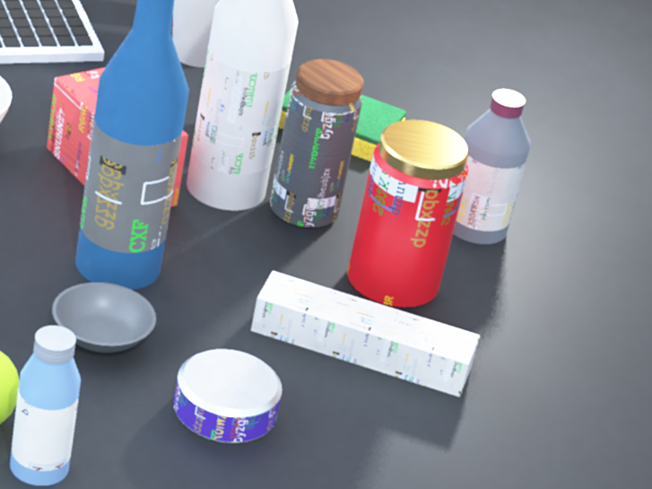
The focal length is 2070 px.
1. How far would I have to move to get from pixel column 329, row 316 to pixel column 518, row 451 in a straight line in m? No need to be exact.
0.2 meters
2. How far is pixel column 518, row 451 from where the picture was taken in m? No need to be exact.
1.7 meters
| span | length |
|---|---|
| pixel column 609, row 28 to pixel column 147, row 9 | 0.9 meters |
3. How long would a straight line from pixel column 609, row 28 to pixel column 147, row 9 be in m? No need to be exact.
0.9 meters
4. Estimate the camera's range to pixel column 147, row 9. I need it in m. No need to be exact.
1.8 meters
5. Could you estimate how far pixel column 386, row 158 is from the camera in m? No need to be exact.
1.9 meters
